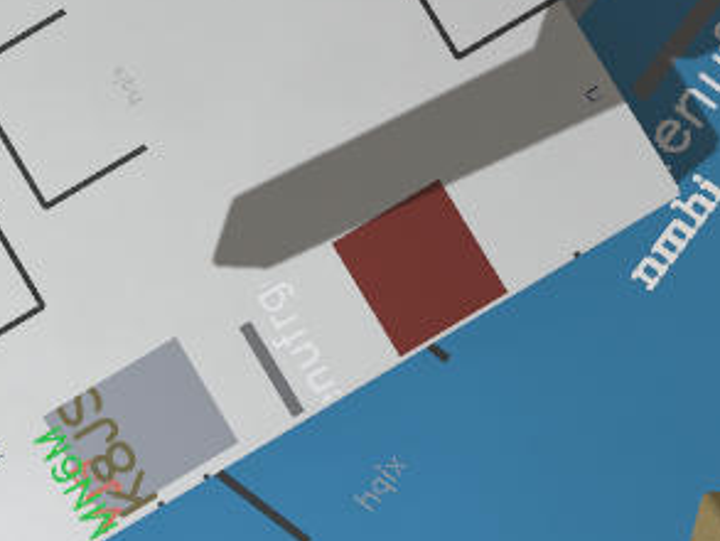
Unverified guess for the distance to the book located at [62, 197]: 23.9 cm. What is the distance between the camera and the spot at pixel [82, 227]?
18.6 cm
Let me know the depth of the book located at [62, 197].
18.6 cm
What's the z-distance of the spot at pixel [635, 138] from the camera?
20 cm
